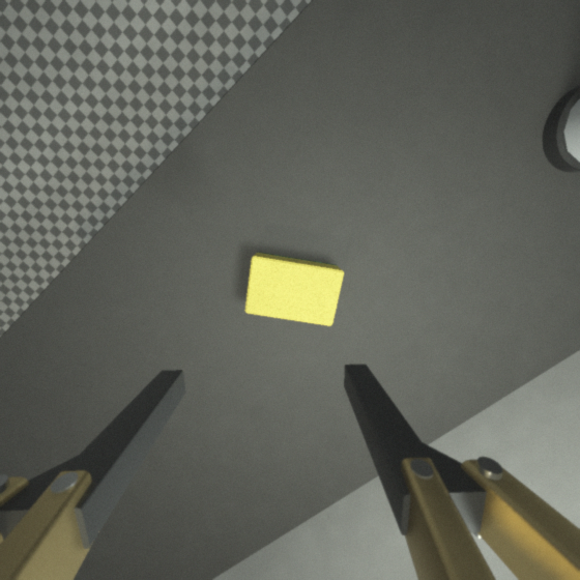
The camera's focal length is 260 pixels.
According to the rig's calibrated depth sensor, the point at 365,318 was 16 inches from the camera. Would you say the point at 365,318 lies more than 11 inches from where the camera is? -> Yes
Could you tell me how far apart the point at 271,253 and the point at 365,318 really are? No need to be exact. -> 7 inches
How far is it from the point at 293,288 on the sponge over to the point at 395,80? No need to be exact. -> 11 inches
